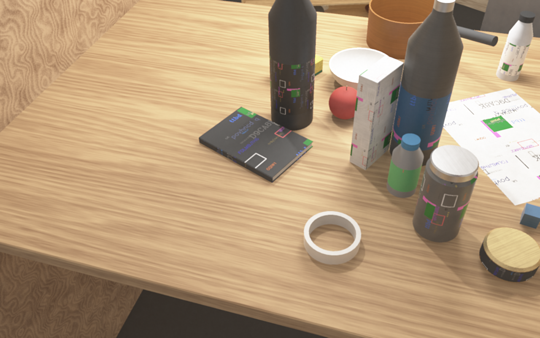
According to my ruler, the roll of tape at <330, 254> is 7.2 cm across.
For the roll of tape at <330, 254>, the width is 7.2 cm.
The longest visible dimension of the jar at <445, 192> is 12.8 cm.
